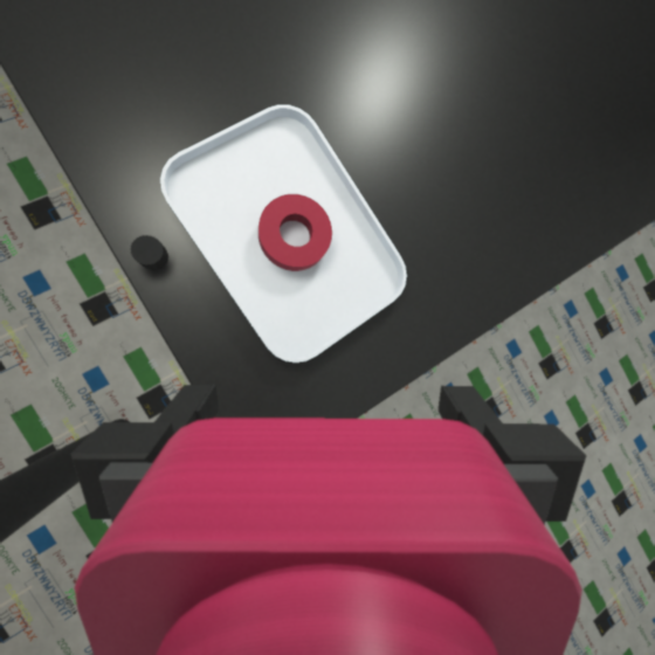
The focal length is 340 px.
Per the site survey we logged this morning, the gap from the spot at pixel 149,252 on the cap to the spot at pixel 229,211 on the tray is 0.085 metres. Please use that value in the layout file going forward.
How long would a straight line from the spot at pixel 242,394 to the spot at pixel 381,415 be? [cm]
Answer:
106.6 cm.
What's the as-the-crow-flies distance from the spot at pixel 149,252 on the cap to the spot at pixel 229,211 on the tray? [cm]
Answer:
8.5 cm.
